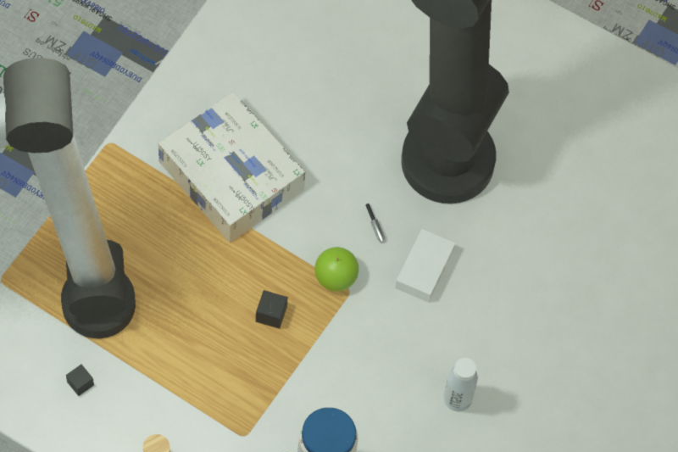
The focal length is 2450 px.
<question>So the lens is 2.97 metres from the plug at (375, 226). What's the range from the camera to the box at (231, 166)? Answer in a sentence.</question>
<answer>It's 2.95 metres away.</answer>
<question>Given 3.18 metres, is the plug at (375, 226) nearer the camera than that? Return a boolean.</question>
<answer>true</answer>
